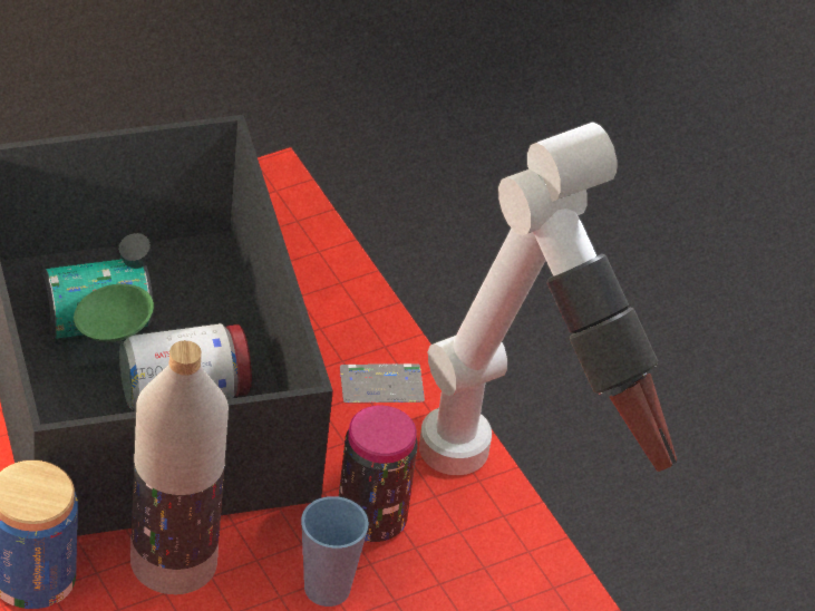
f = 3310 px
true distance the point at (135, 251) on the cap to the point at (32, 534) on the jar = 0.42 metres
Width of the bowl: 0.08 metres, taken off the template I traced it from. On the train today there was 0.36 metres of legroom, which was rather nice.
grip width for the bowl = 0.08 metres
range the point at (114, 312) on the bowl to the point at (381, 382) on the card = 0.28 metres
